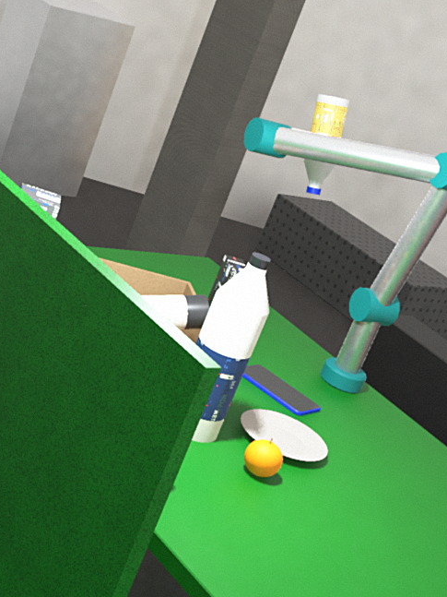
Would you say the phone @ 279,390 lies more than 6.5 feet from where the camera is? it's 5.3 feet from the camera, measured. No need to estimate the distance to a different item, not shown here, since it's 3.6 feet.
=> No
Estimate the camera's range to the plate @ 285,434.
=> 4.9 feet
